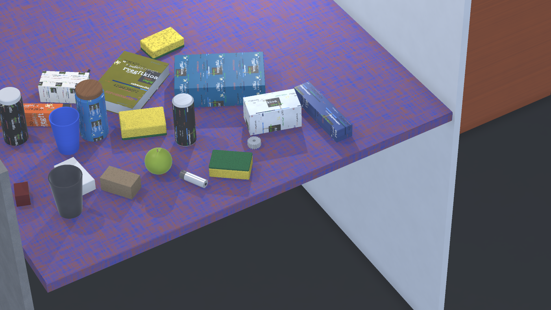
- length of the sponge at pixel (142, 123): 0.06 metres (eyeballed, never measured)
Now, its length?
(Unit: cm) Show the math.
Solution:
Distance from the camera ≈ 367.6 cm
Opposite edges: (120, 126), (165, 120)
Span in the image = √((165 − 120)² + (126 − 120)²) = 45 px
Focal length ≈ 1480 px
True span = distance from the camera × span in the image / focal length = 367.6 × 45 / 1480 = 11.2 cm
